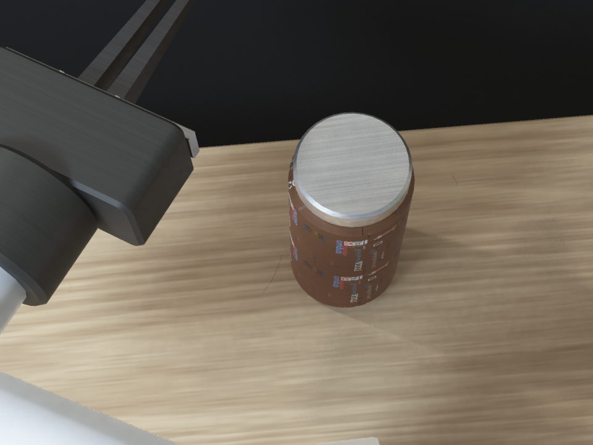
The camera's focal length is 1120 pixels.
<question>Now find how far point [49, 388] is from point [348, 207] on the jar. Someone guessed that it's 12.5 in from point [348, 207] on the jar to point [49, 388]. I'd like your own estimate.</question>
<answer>10.1 in</answer>
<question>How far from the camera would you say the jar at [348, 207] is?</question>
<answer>24.8 in</answer>
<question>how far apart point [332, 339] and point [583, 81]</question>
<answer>18.5 in</answer>
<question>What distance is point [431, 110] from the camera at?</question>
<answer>44 in</answer>
